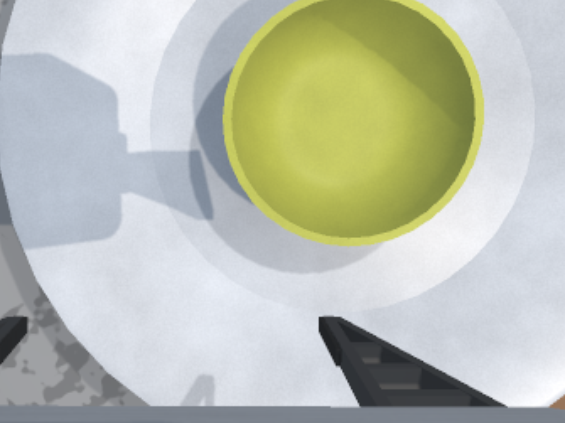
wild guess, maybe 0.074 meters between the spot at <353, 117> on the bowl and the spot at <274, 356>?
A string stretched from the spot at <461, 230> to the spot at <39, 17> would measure 0.178 meters.
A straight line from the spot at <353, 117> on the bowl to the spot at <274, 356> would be 0.098 meters long.
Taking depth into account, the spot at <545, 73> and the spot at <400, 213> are 0.078 meters apart.
